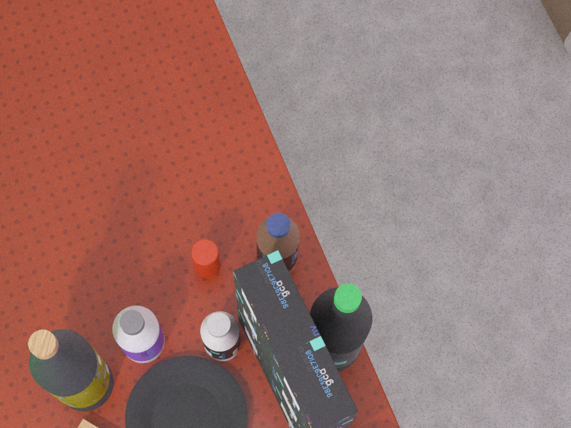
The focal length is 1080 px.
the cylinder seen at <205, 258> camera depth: 144 cm
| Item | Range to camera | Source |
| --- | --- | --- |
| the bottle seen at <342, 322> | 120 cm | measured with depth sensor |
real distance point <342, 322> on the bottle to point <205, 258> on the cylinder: 25 cm
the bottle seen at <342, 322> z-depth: 120 cm
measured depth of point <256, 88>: 252 cm
